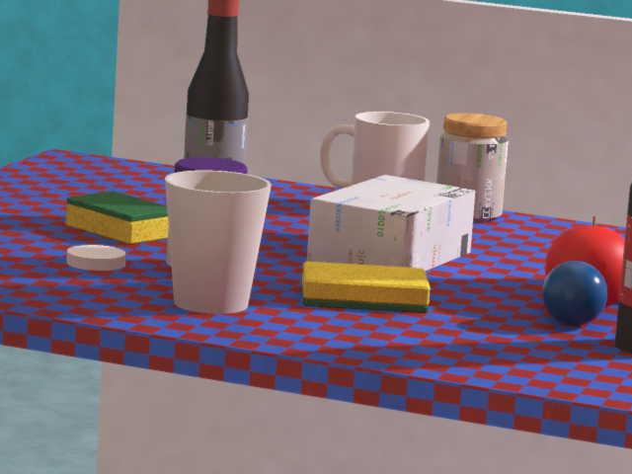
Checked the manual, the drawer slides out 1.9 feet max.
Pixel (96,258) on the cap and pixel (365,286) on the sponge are 0.8 feet apart.
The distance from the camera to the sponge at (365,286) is 7.1 feet.
